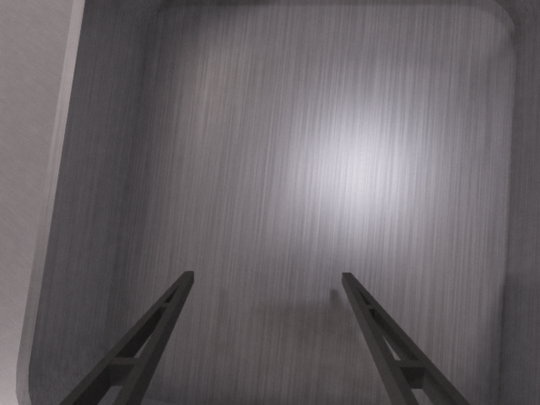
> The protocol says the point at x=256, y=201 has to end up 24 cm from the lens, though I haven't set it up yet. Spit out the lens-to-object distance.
Around 23.4 cm
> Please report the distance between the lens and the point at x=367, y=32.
Around 23.3 cm
